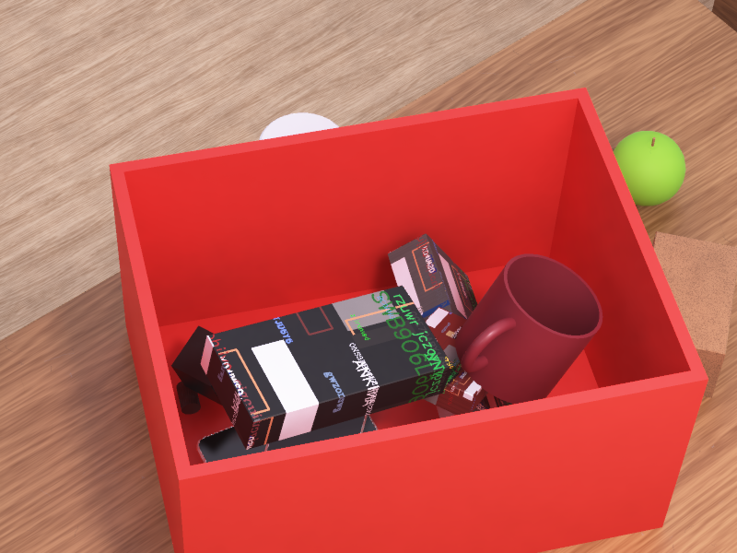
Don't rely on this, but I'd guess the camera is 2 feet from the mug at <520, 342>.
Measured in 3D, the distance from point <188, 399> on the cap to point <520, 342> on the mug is 1 foot.
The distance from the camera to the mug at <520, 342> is 5 feet.
